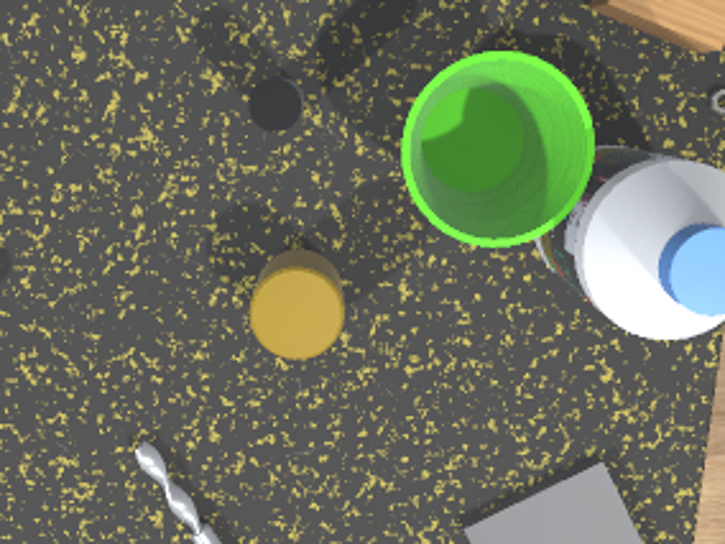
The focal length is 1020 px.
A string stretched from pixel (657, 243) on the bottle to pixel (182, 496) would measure 260 millimetres.
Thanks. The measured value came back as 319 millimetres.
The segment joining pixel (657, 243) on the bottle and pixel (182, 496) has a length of 319 millimetres.
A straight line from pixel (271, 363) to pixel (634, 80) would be 260 millimetres long.
